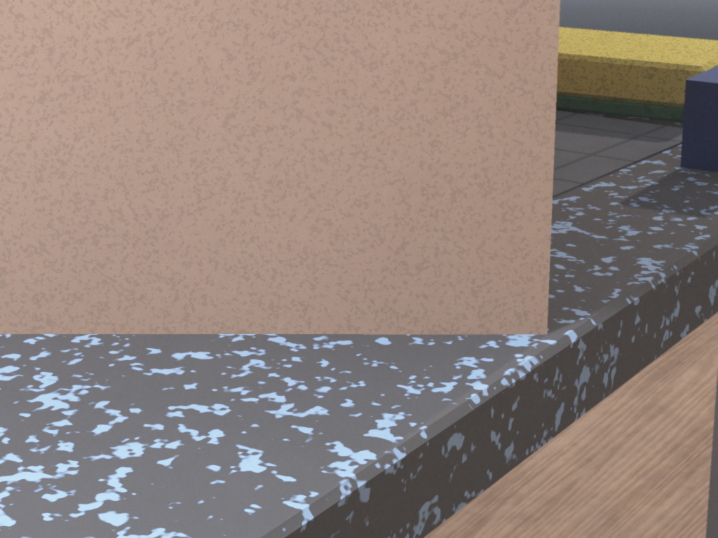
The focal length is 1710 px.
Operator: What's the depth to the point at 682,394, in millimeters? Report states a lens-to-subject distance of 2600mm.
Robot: 2600mm
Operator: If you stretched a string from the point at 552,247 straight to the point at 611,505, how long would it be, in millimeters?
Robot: 1783mm
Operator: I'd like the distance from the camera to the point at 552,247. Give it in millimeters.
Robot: 492mm
